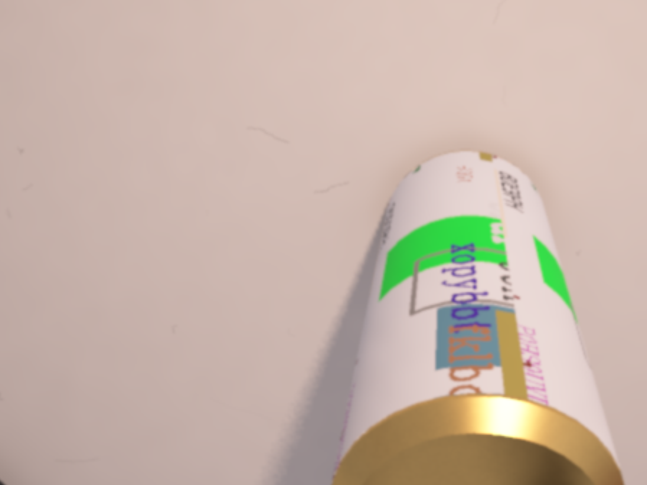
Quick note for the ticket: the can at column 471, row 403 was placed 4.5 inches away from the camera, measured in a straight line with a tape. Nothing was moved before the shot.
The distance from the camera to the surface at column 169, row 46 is 9.2 inches.
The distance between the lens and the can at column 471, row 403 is 4.5 inches.
